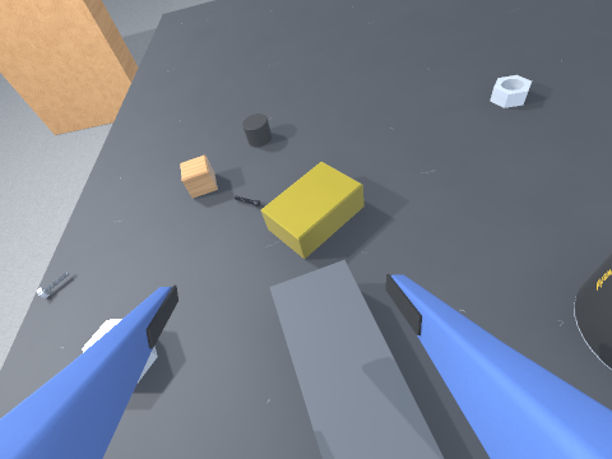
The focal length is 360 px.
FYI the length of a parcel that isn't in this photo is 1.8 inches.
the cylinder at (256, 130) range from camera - 13.2 inches
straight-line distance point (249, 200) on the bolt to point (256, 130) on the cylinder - 3 inches
